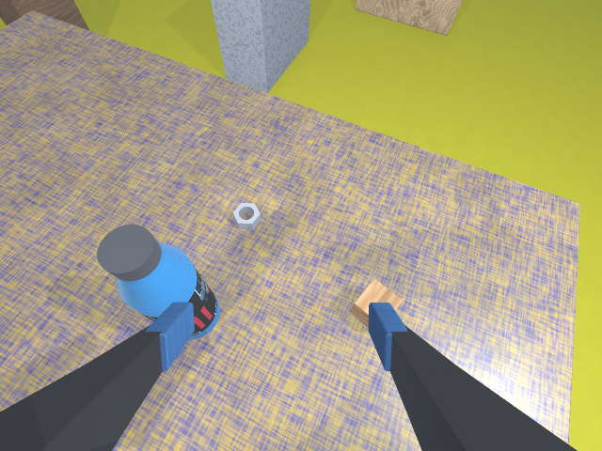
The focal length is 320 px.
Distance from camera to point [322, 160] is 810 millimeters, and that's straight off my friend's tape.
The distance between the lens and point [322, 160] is 810 millimeters.
